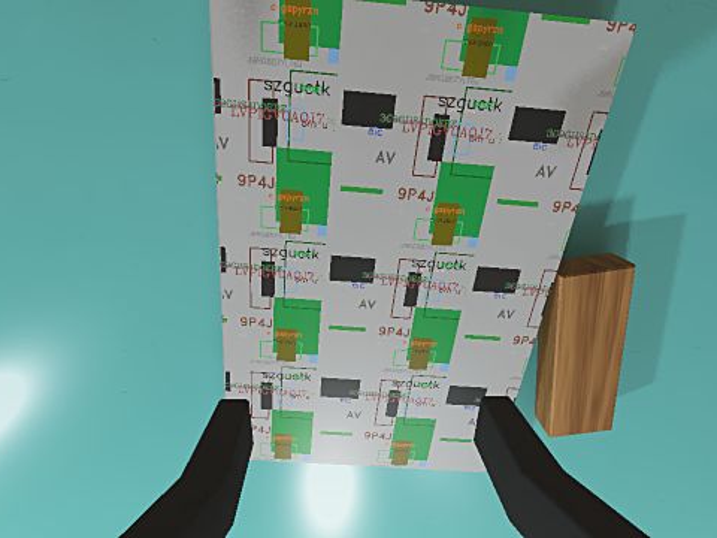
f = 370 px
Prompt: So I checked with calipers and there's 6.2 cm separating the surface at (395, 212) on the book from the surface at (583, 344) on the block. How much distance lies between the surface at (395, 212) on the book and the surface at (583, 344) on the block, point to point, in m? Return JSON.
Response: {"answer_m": 0.062}

